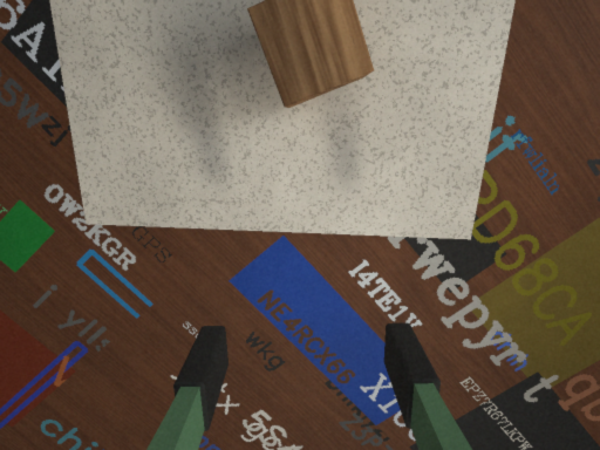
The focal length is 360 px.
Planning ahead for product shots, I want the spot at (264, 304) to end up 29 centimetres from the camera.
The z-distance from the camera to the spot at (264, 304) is 24.5 centimetres.
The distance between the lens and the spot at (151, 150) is 21.5 centimetres.
